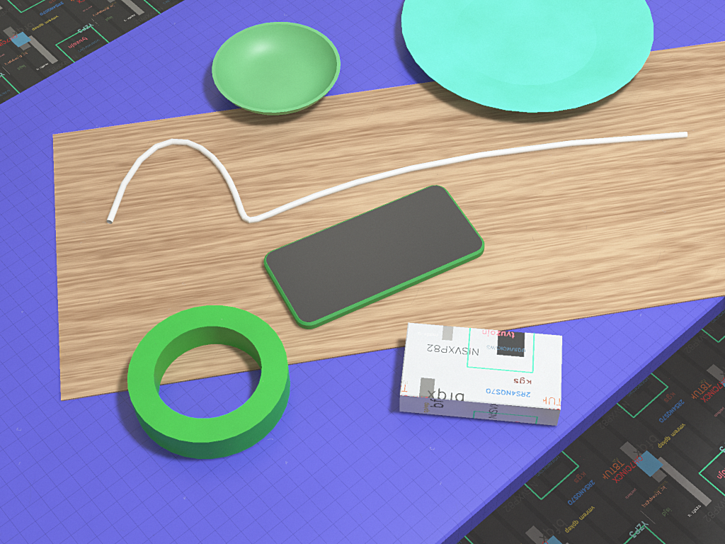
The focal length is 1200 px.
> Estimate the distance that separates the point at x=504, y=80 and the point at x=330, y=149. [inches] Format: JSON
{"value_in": 6.6}
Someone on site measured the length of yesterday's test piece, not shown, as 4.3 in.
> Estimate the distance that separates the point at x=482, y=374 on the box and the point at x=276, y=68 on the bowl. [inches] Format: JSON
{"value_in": 14.3}
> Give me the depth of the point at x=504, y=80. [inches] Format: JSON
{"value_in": 40.7}
